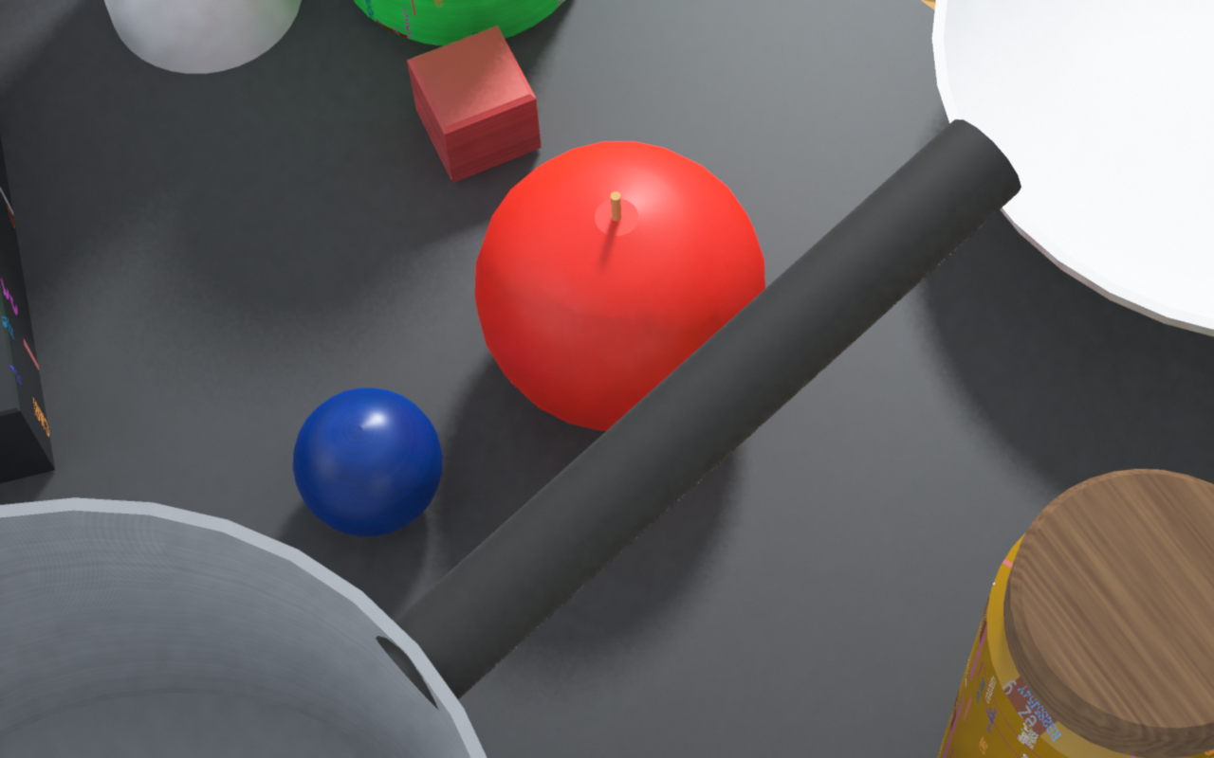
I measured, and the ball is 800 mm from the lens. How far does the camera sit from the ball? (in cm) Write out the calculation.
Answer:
Distance ~ 80.0 cm (your figure)
There's nothing to calculate: the depth is 80.0 cm.
